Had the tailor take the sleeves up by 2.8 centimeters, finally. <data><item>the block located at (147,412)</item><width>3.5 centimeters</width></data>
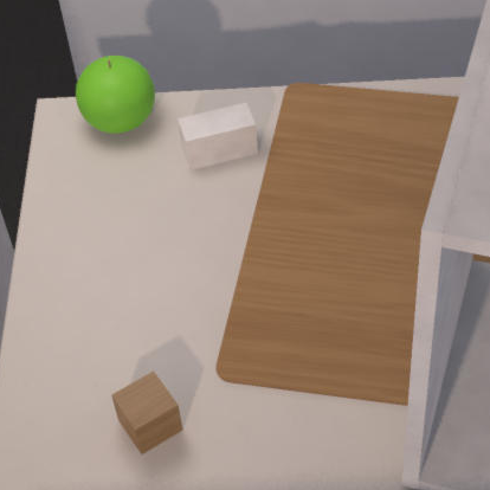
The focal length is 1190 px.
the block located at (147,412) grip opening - 3.5 centimeters
